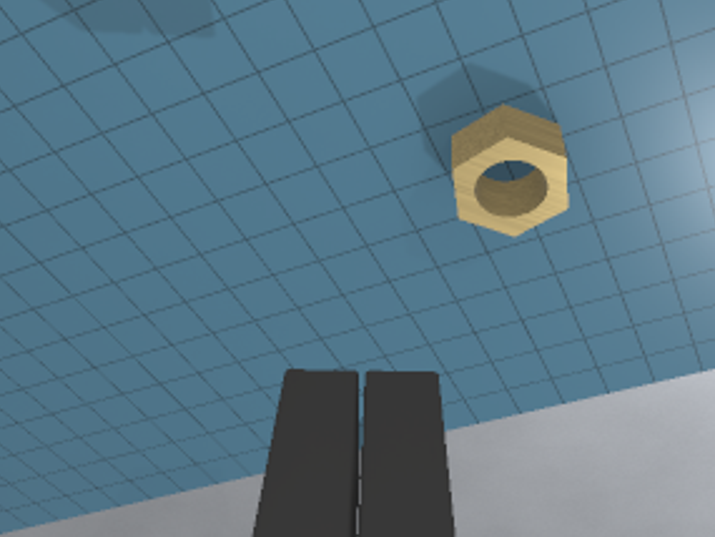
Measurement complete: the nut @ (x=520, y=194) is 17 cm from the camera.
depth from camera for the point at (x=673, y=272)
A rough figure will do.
19 cm.
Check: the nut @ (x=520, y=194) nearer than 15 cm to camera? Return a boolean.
false
